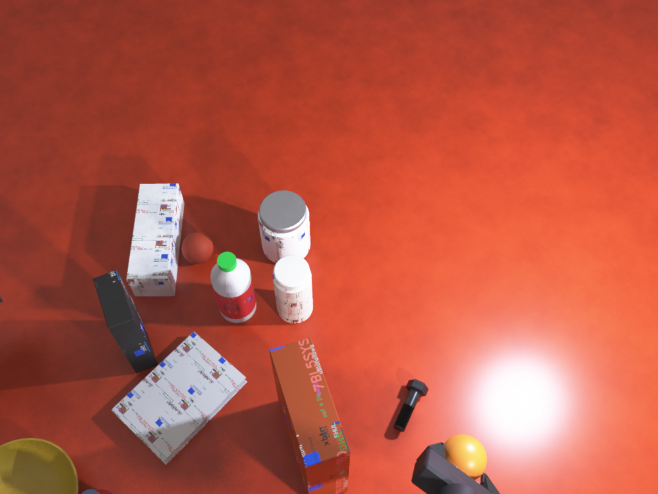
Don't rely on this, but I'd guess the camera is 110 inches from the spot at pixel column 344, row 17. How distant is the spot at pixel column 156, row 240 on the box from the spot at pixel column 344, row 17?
They're about 28.1 inches apart.
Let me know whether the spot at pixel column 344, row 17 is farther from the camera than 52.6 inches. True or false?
True
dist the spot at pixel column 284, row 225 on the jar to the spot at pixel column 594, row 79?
That's roughly 30.9 inches.
